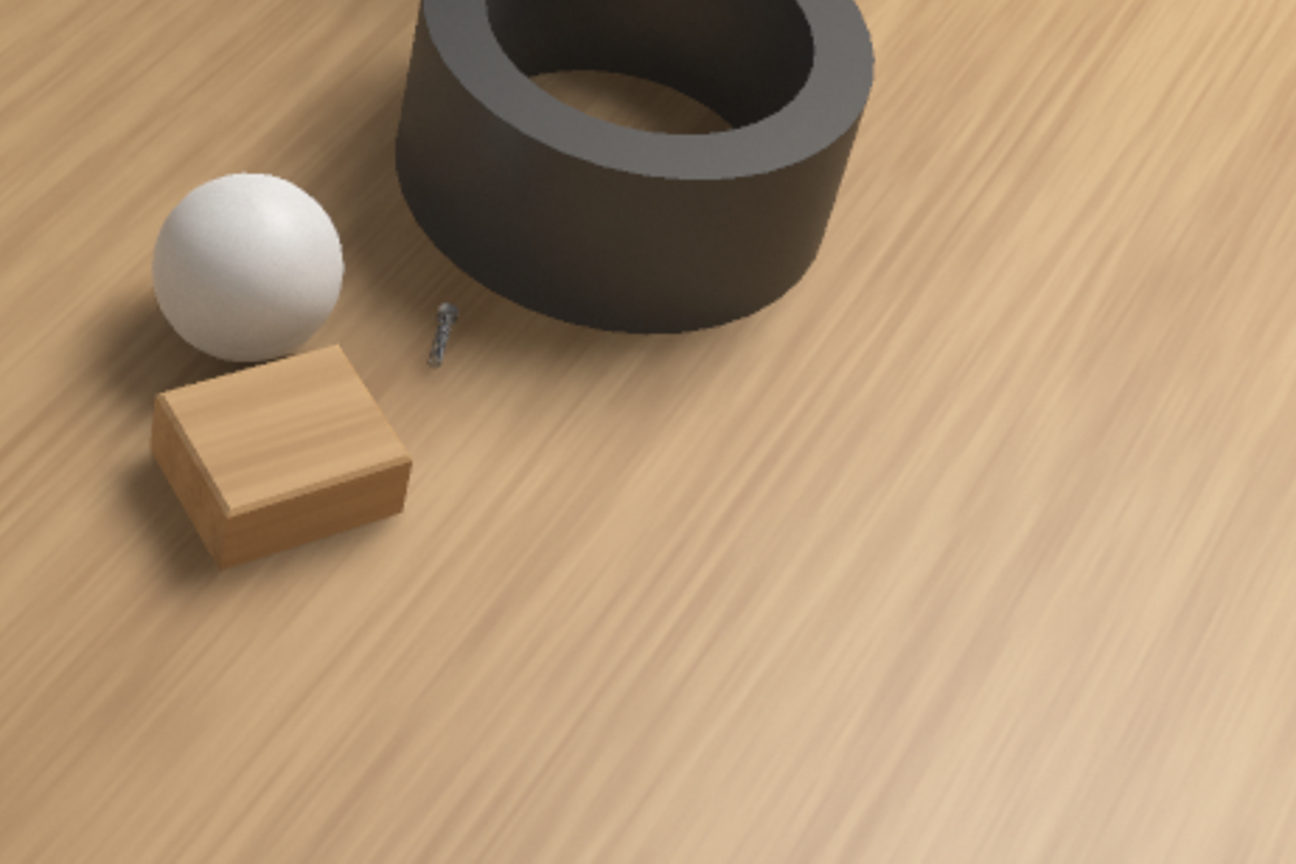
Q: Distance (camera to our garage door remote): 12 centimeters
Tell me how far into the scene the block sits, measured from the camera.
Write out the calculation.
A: Actual size ≈ 4.5 cm
Opposite edges: (171, 488), (385, 420)
Apparent size = √((385 - 171)² + (488 - 420)²) = 225 px
Focal length ≈ 2840 px
Distance from the camera = focal length · actual size / apparent size = 2840 · 4.5 / 225 = 56.8 cm
